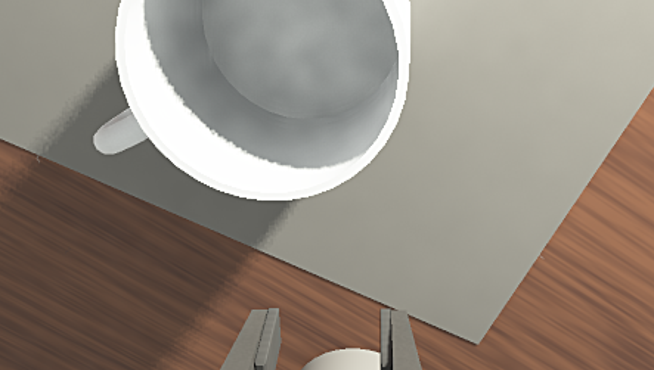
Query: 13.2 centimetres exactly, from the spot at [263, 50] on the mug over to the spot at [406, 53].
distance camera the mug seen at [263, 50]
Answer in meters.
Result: 0.359
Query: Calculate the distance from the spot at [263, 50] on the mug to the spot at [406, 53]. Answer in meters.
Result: 0.132
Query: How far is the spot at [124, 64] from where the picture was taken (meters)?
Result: 0.264
